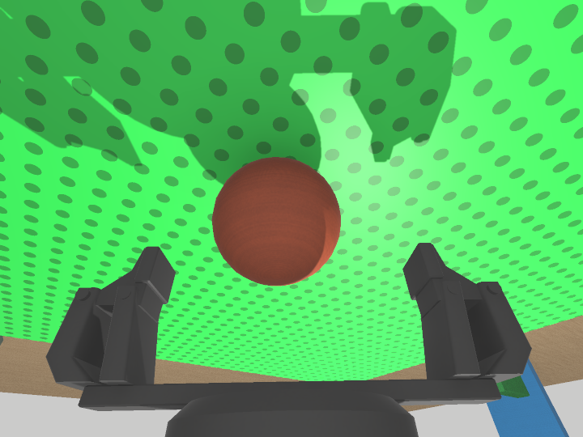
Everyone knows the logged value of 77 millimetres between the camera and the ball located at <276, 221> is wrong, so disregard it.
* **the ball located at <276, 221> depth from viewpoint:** 104 millimetres
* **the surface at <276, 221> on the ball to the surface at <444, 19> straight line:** 89 millimetres
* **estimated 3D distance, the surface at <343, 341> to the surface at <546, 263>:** 207 millimetres
